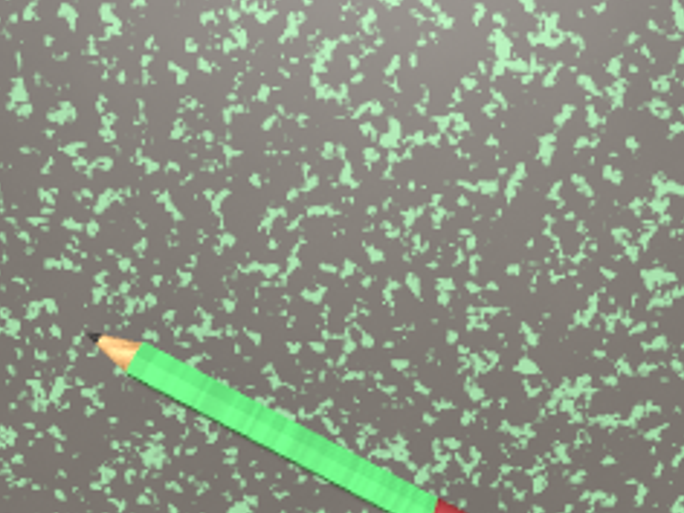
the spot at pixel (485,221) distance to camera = 20.6 centimetres
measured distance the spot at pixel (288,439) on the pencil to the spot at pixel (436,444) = 3.7 centimetres
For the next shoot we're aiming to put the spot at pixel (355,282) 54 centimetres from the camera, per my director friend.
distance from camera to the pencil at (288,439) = 20.7 centimetres
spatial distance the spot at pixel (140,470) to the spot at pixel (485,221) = 10.6 centimetres
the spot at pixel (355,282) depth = 21 centimetres
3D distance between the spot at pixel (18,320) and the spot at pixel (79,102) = 5.5 centimetres
